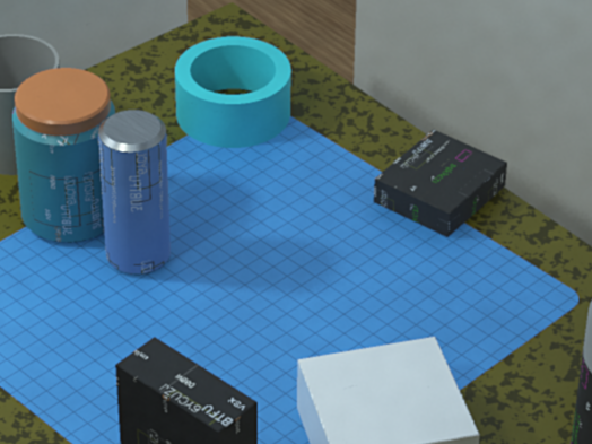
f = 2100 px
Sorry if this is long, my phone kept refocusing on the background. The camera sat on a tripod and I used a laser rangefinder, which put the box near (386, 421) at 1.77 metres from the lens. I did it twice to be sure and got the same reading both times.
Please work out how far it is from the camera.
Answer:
1.77 metres
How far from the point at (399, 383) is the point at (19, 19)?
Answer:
0.73 metres
